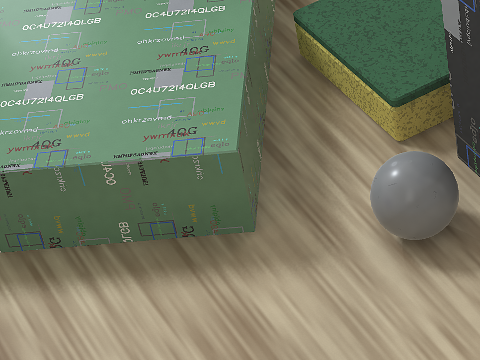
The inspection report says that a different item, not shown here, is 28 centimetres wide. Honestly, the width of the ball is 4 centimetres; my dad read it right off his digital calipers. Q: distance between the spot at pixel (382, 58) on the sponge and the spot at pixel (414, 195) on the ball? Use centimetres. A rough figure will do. 12
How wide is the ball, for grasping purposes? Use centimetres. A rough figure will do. 4
